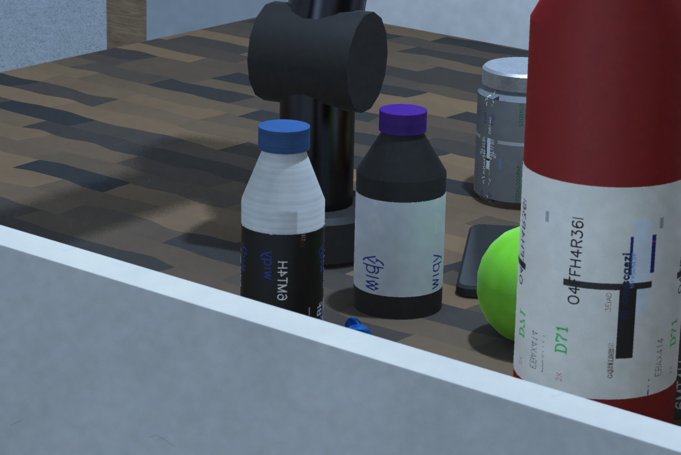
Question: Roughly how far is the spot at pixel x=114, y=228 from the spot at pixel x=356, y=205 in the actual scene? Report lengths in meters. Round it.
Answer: 0.24

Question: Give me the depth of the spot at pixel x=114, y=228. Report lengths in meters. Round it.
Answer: 1.52

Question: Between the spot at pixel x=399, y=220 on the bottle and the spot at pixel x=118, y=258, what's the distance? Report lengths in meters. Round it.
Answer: 0.23

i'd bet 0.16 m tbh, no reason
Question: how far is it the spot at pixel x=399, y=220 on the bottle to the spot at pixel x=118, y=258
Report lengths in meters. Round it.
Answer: 0.23

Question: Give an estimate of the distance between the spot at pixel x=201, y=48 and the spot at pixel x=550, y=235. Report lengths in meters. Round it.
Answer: 1.03

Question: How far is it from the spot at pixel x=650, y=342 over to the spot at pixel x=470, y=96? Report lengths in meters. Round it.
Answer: 0.83

